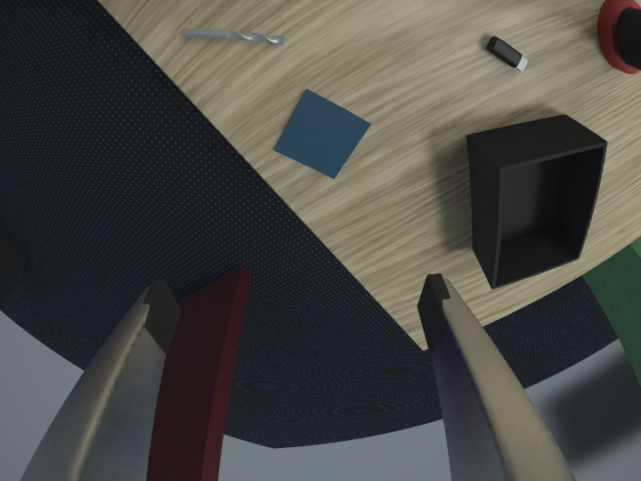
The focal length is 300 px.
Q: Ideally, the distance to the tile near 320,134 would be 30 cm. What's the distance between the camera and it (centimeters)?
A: 26.2
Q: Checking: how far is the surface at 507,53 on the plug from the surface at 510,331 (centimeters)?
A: 244
